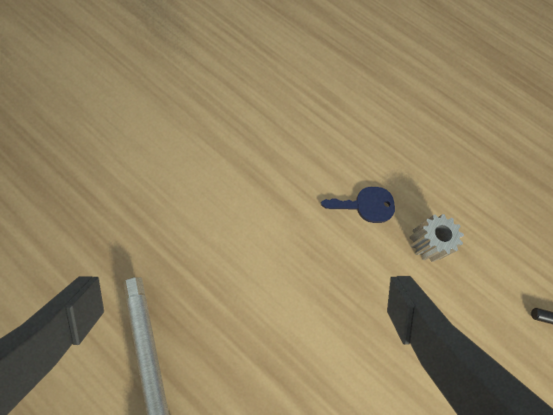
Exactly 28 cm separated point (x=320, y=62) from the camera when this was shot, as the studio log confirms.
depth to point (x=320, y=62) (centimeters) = 28
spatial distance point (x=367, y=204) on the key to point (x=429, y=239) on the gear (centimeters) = 4.2
